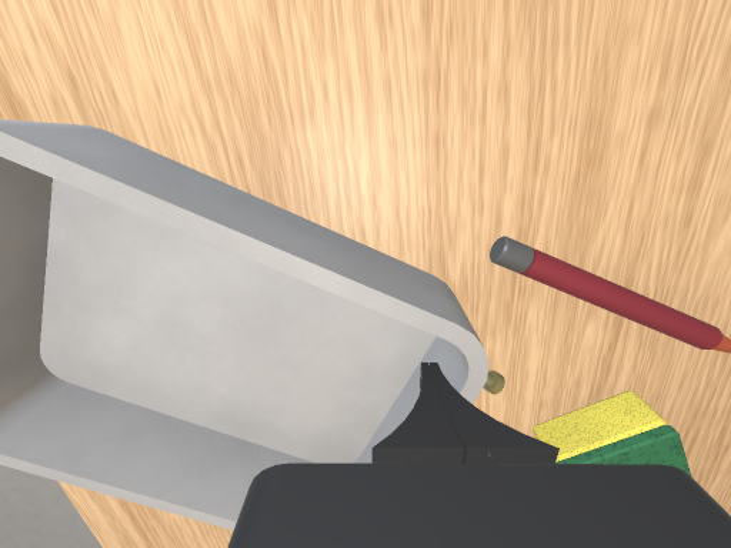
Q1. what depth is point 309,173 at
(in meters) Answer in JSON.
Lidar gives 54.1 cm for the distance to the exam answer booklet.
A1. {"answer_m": 0.138}

